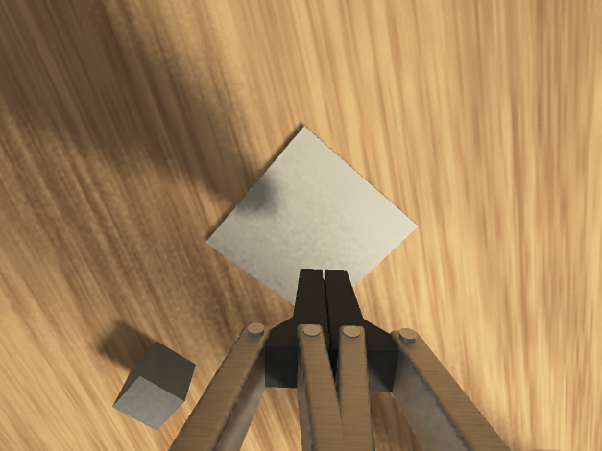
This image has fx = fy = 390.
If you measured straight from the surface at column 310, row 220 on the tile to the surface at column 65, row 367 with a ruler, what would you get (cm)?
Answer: 15.5 cm
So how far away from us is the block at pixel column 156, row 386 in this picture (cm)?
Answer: 18.2 cm
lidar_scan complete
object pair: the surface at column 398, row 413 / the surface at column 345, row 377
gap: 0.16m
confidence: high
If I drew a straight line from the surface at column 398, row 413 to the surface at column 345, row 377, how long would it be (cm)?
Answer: 16 cm
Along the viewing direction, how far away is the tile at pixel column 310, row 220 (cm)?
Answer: 17.5 cm
